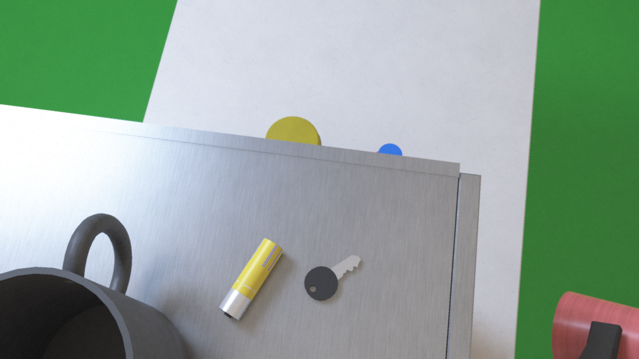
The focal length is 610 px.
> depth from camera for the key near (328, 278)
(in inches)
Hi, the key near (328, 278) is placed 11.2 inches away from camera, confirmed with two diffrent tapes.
11.2 inches
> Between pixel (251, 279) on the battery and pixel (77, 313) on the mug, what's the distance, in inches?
3.2 inches
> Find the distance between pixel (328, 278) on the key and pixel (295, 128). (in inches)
12.8 inches
